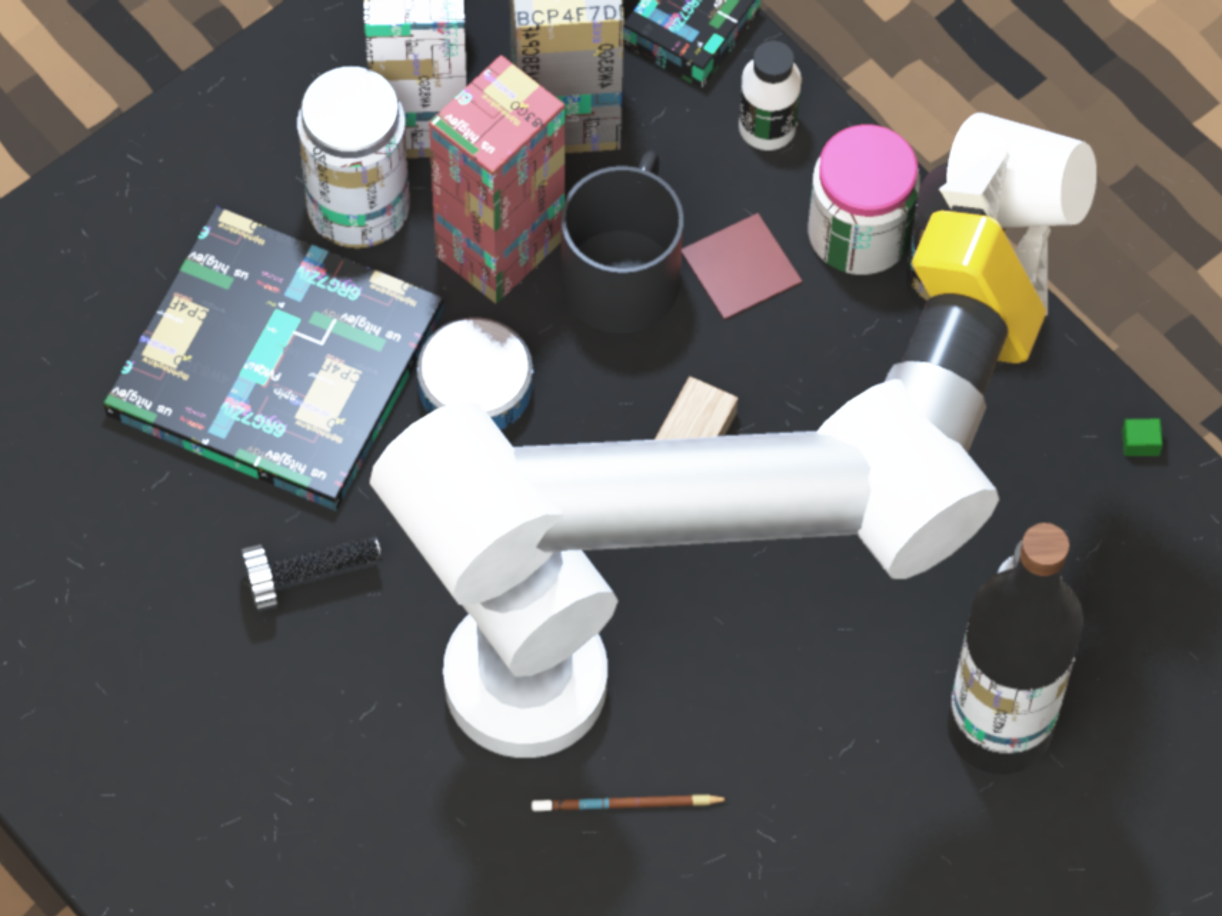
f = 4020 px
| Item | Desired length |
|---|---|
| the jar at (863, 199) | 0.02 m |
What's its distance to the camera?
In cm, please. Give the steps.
True size ~ 11.3 cm
Opposite edges: (852, 271), (875, 126)
Size in pixels = sqrt((875 - 852)**2 + (271 - 126)**2) = 147 px
Distance from the camera = focal length * true size / size in pixels = 4020 * 11.3 / 147 = 309.0 cm
